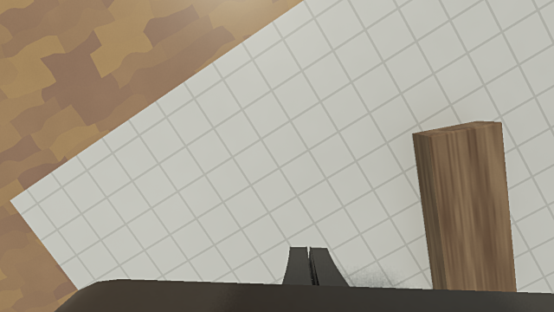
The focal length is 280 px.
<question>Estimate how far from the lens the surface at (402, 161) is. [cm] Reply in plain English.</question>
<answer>The camera is 19 cm from the surface at (402, 161).</answer>
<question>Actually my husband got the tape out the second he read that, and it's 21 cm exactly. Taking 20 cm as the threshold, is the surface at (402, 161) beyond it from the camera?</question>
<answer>yes</answer>
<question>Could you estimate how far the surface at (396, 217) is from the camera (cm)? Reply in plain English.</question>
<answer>22 cm from the camera.</answer>
